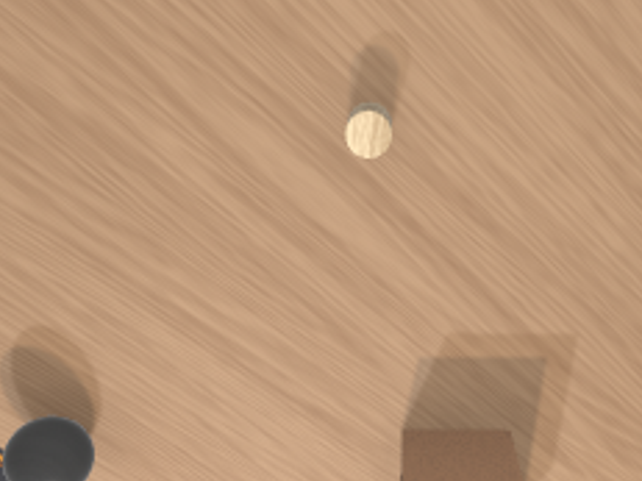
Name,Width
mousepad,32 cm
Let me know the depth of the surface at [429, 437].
about 49.5 cm
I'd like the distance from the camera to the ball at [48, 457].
about 48.1 cm
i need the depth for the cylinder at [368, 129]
about 39.2 cm
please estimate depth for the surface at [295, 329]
about 48 cm
